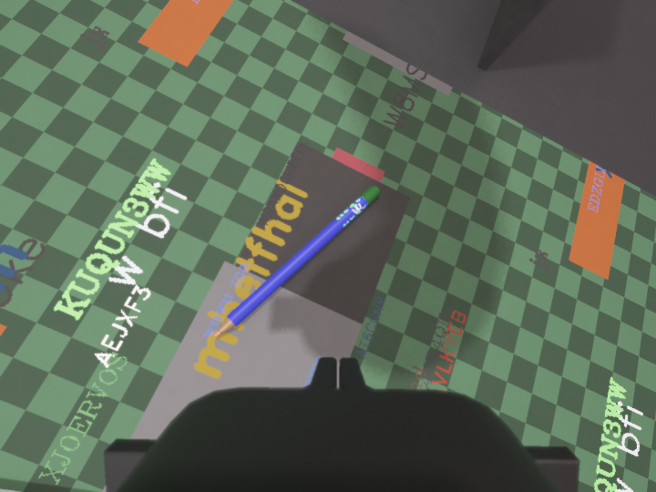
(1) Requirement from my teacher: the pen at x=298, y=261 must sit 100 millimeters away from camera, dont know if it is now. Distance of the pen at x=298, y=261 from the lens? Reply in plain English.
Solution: Measured from the camera, the pen at x=298, y=261 is 205 millimeters away.
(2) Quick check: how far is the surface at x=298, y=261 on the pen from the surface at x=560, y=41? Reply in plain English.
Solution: As the crow flies, the surface at x=298, y=261 on the pen to the surface at x=560, y=41 is 1760 millimeters.
